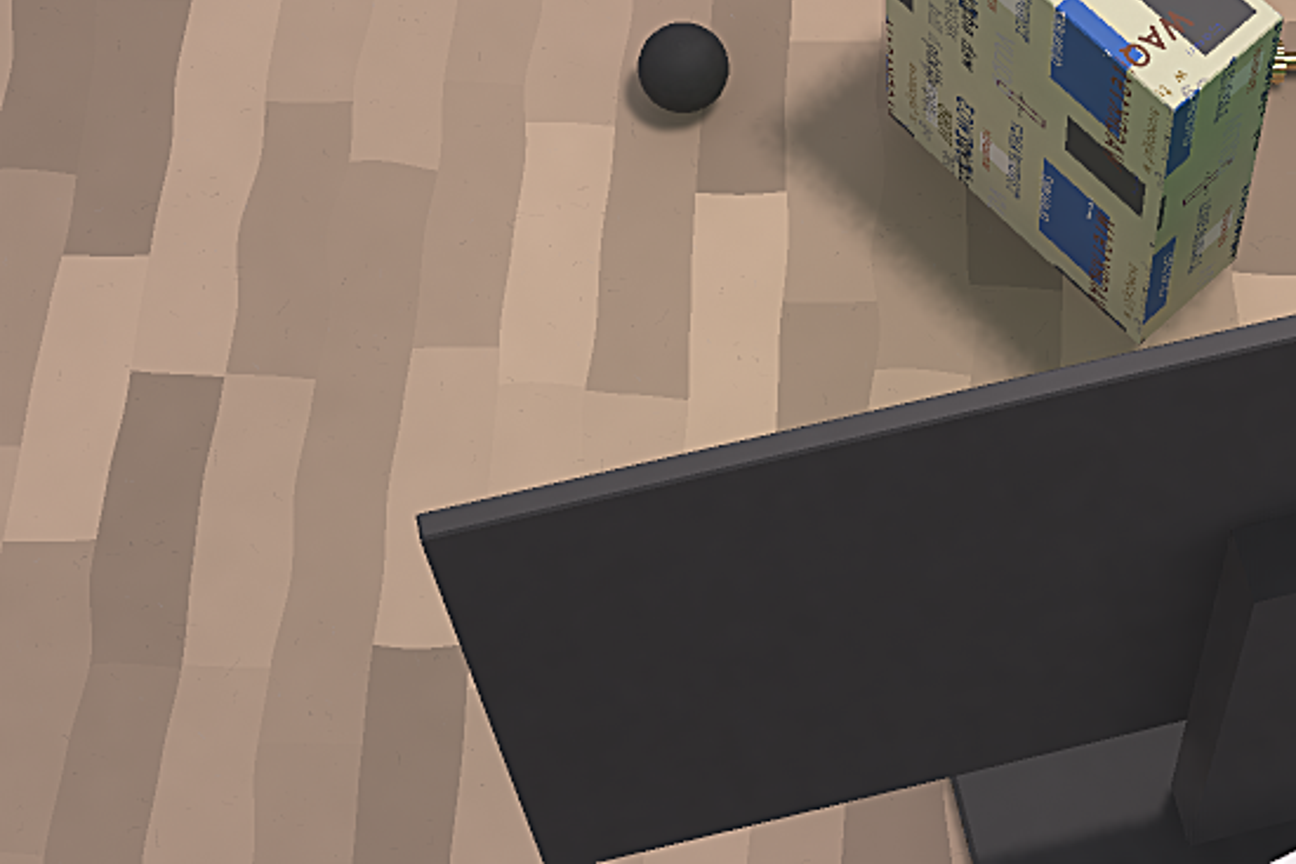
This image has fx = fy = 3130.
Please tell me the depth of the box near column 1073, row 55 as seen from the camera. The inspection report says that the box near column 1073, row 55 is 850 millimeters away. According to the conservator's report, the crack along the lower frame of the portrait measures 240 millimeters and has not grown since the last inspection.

850 millimeters

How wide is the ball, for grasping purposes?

27 millimeters

